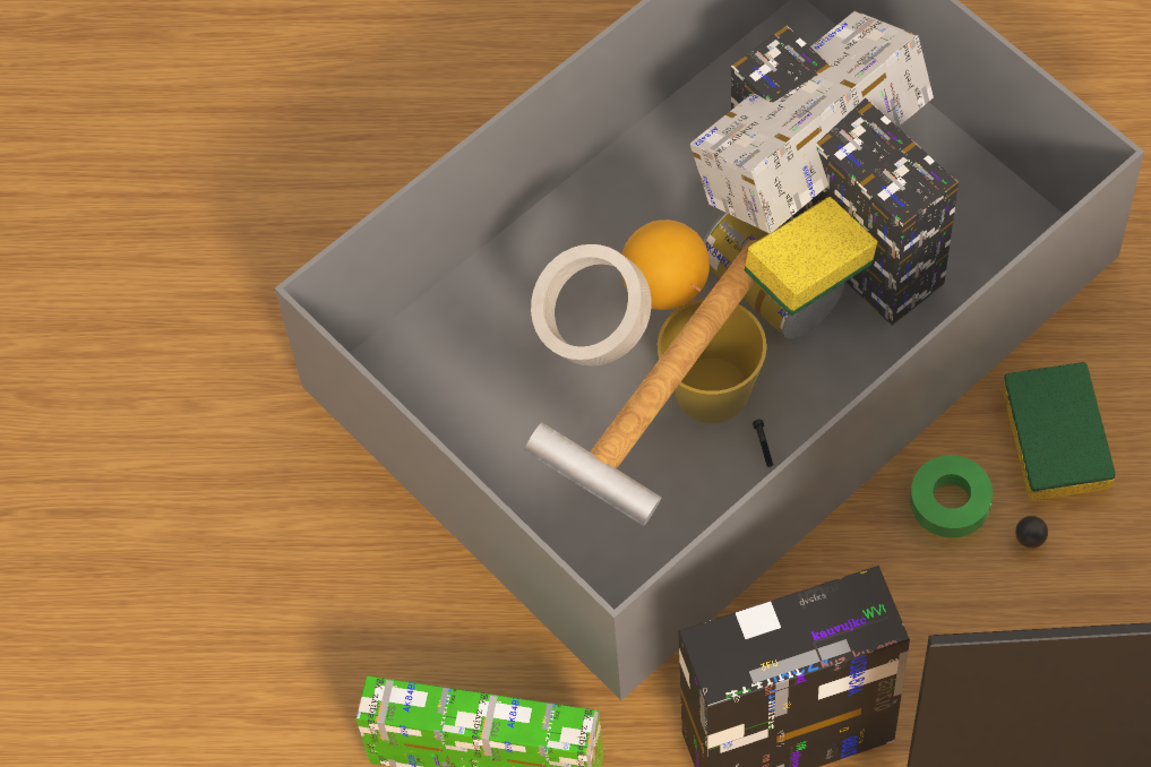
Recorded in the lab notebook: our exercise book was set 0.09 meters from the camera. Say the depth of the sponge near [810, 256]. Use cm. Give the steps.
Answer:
True size: about 6.8 cm
Edges: (789, 221), (832, 289)
Size in pixels = sqrt((832 - 789)^2 + (289 - 221)^2) = 80 px
Focal length: about 2800 px
Distance = focal length * true size / size in pixels = 2800 * 6.8 / 80 = 238.0 cm
